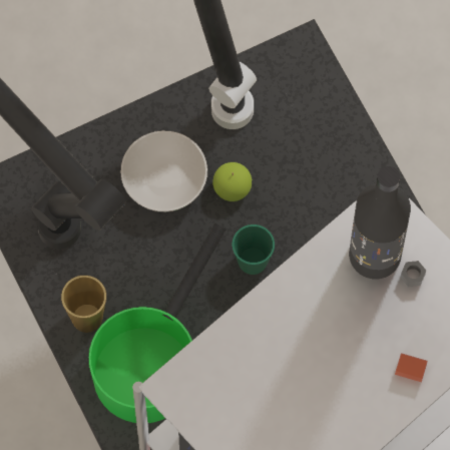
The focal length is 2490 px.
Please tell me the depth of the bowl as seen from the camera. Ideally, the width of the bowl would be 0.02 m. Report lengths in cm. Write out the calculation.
Physical span ~ 14.2 cm
Edges: (121, 171), (206, 171)
Span in the image = 206 - 121 = 85 px
Distance = focal length * physical span / span in the image = 2490 * 14.2 / 85 = 416.0 cm
